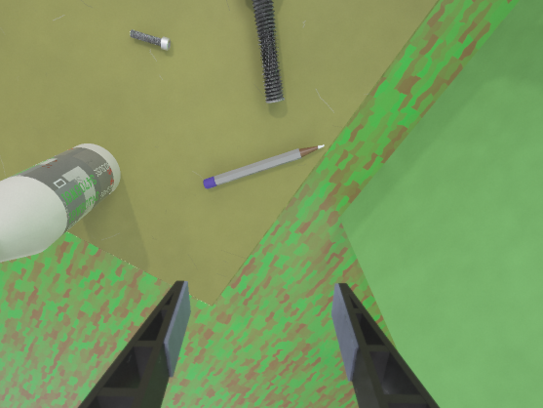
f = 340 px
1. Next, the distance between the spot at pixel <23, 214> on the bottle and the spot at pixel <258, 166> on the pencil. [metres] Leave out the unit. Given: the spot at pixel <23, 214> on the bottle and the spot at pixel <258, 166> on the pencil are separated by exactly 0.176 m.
0.176
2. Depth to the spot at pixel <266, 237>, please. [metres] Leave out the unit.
1.052
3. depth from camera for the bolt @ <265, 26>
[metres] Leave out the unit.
0.244
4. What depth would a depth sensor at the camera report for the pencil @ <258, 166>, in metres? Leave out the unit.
0.296
